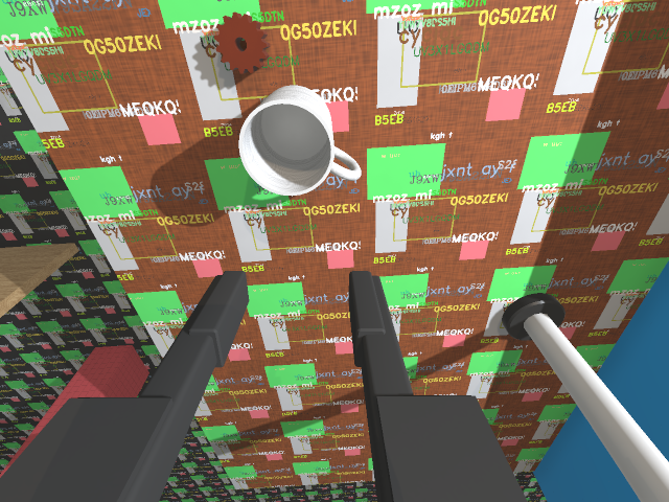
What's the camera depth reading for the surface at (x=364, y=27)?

In camera coordinates, the surface at (x=364, y=27) has a depth of 30.2cm.

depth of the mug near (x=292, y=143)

The range from the camera to the mug near (x=292, y=143) is 35.6cm.

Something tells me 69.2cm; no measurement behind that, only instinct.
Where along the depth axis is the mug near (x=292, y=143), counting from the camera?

The mug near (x=292, y=143) sits 35.6cm from the camera.

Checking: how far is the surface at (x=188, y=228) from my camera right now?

The depth of the surface at (x=188, y=228) is 41.5cm.

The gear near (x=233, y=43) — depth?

Measured from the camera, the gear near (x=233, y=43) is 28.7cm away.

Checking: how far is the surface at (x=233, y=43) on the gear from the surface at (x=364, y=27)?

Measured point to point, the surface at (x=233, y=43) on the gear and the surface at (x=364, y=27) are 12.4cm apart.

